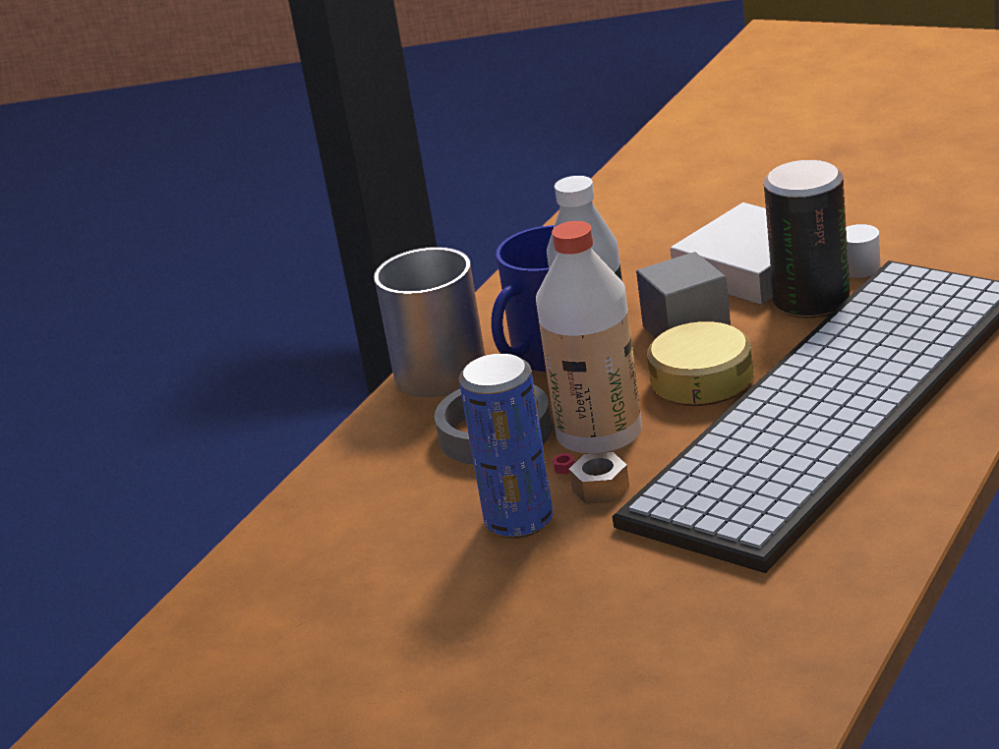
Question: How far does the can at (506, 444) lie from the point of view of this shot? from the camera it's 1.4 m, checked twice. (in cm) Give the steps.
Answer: Distance from the camera ~ 140.0 cm (your figure)
So the depth is 140.0 cm.
